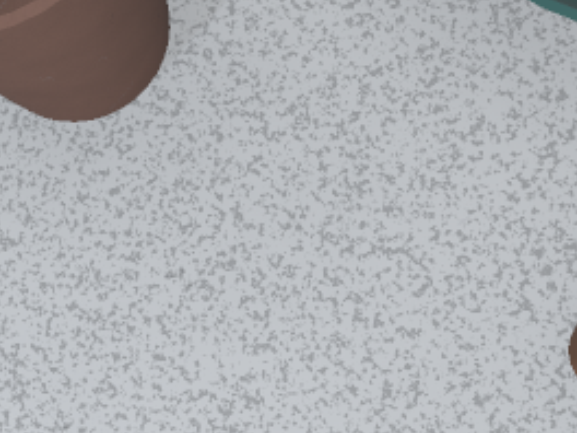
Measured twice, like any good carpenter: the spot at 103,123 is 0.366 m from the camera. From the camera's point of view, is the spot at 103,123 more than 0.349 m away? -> Yes.
